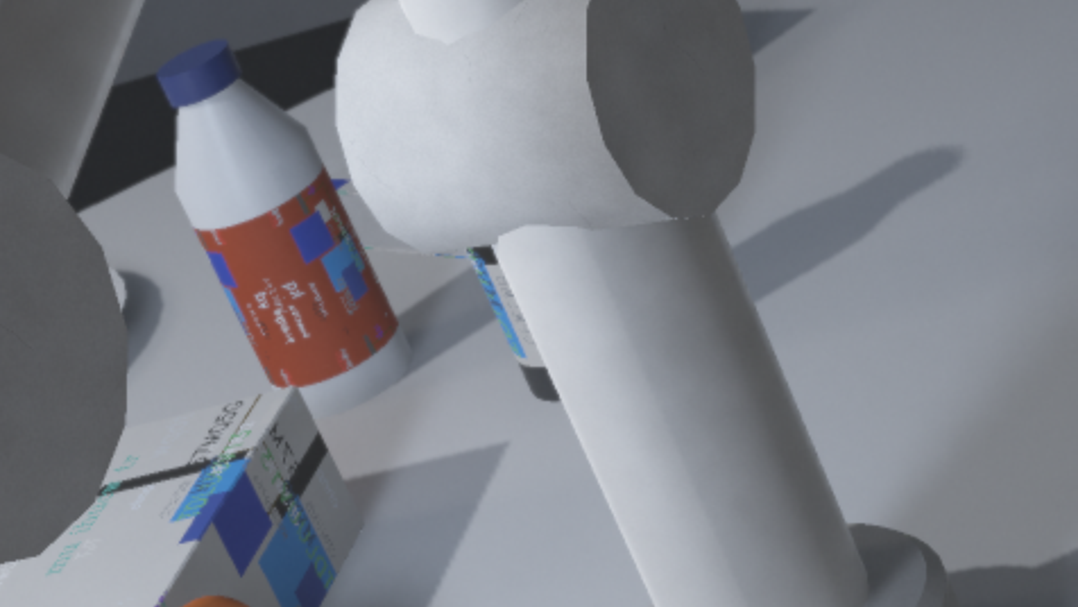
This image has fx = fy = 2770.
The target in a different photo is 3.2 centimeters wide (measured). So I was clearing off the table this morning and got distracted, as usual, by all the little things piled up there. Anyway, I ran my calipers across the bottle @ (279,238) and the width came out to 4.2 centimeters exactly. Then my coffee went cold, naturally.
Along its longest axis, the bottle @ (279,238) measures 11.5 centimeters.
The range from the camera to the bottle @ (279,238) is 79.5 centimeters.
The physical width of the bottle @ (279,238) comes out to 4.2 centimeters.
